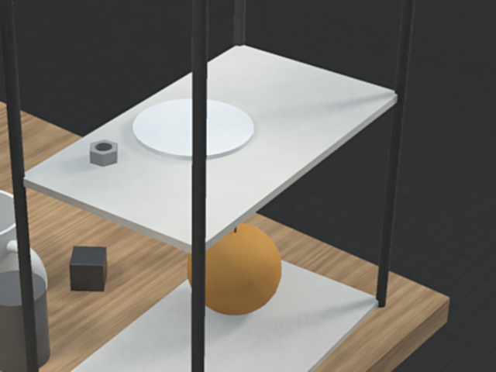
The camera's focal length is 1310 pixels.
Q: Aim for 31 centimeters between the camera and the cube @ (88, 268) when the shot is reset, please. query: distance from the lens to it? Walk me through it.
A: Real size ≈ 3.3 cm
Edges: (69, 268), (107, 269)
Apparent size = √((107 − 69)² + (269 − 268)²) = 38 px
Distance from the camera = focal length × real size / apparent size = 1310 × 3.3 / 38 = 113.8 cm
